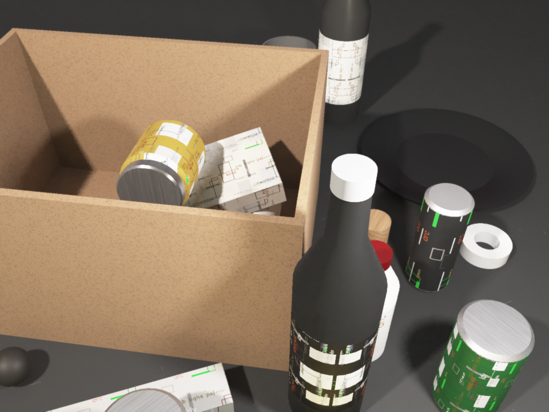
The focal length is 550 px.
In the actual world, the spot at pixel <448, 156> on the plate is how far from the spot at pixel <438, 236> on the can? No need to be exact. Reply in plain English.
As the crow flies, the spot at pixel <448, 156> on the plate to the spot at pixel <438, 236> on the can is 12 inches.
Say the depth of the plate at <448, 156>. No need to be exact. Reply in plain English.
The plate at <448, 156> has a depth from the camera of 34 inches.
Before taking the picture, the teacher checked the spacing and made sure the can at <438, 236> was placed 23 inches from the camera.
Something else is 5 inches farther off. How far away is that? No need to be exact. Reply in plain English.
That comes to 28 inches.
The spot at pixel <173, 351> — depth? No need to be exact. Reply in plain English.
The distance between the lens and the spot at pixel <173, 351> is 23 inches.
